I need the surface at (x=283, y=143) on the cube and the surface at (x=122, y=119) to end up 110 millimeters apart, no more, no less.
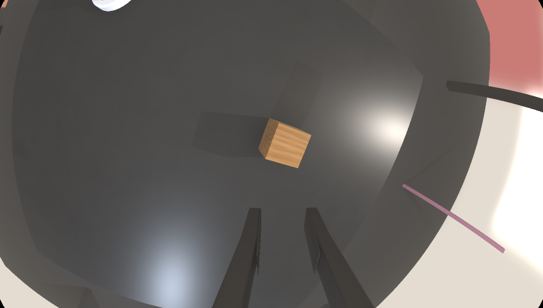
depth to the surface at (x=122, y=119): 215 millimeters.
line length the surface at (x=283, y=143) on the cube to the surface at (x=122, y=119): 234 millimeters.
